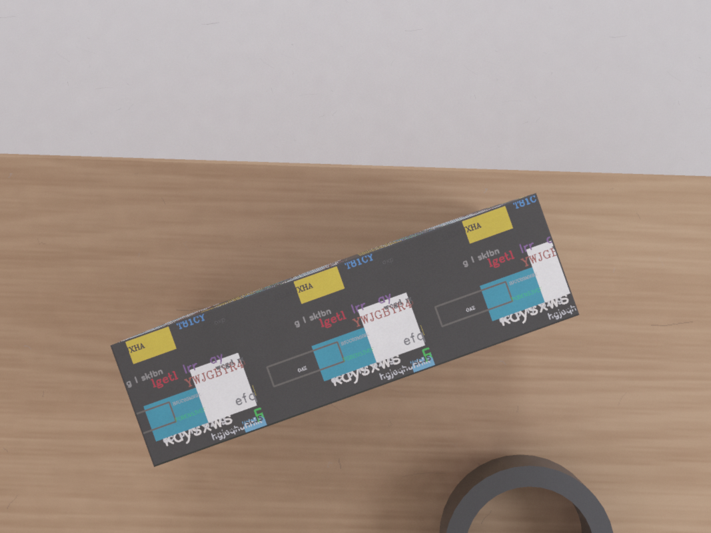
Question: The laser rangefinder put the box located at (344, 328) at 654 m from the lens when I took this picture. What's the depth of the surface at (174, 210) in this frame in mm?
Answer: 924mm

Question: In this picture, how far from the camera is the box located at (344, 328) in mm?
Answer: 654 m can't be right. It looks like about 654mm.

